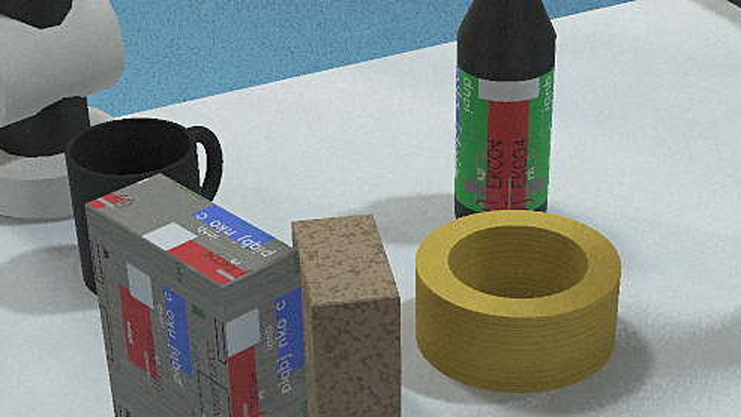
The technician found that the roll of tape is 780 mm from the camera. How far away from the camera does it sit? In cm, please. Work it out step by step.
Distance from the camera = 78.0 cm (given)
So the depth is 78.0 cm.
